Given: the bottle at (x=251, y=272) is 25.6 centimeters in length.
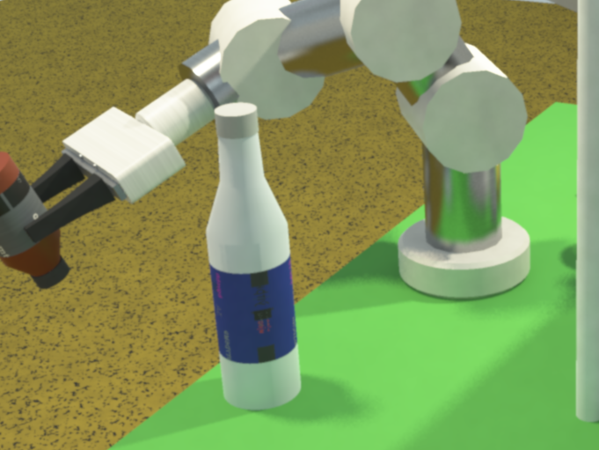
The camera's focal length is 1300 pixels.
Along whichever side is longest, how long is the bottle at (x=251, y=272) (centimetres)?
25.6 centimeters

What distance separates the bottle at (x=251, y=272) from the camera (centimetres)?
~102.9 centimeters

